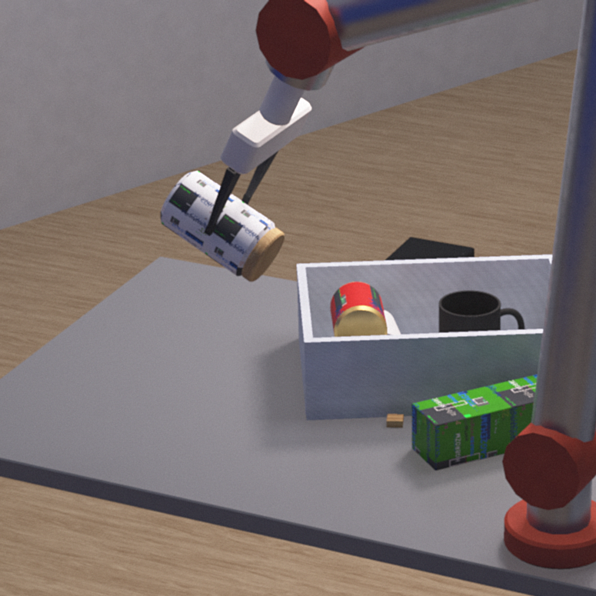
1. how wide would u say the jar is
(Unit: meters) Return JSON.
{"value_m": 0.08}
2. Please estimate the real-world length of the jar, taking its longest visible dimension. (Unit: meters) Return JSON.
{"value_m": 0.16}
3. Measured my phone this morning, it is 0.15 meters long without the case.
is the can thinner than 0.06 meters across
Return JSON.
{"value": false}
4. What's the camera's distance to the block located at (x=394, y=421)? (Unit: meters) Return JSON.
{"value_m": 3.26}
